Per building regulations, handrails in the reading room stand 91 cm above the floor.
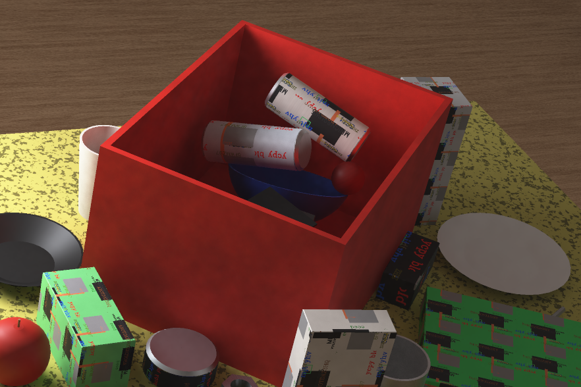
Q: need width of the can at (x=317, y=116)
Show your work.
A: Depth ≈ 196.2 cm
Edge pixels: (307, 131), (328, 100)
Size in the image = √((328 - 307)² + (131 - 100)²) = 37 px
Focal length ≈ 1550 px
Actual size = depth × size in the image / focal length = 196.2 × 37 / 1550 = 4.7 cm
